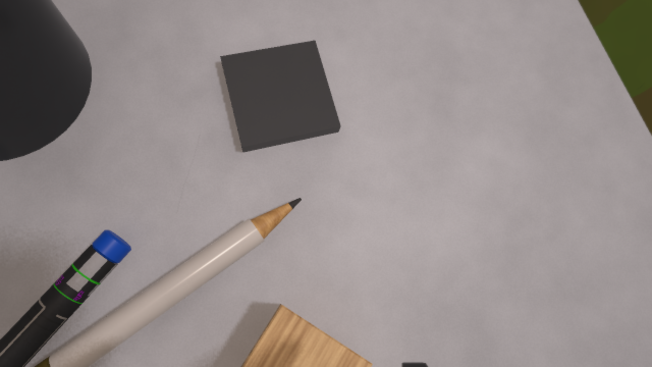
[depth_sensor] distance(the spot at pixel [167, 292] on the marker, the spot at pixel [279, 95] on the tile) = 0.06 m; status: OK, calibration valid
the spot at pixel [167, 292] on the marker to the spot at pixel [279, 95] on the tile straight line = 0.06 m.
